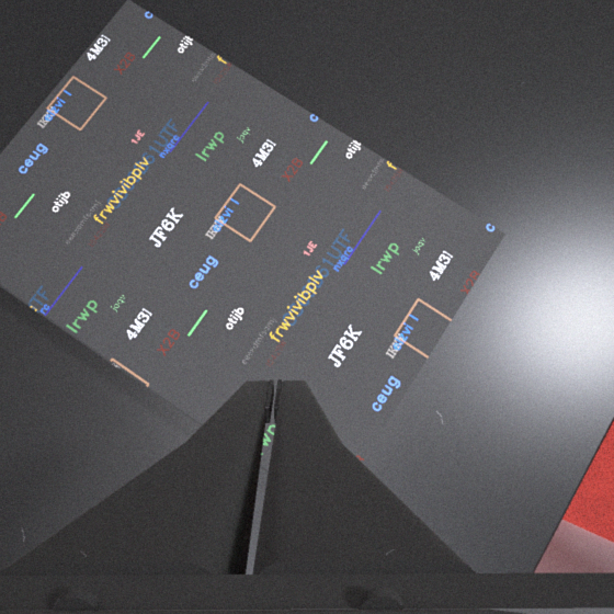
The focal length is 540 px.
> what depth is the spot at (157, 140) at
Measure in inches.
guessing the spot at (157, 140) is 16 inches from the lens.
10.5 inches
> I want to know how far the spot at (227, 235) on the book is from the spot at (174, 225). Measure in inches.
1 inch
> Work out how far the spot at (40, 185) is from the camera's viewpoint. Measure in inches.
10.3 inches
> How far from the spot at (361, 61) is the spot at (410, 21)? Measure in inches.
1.5 inches
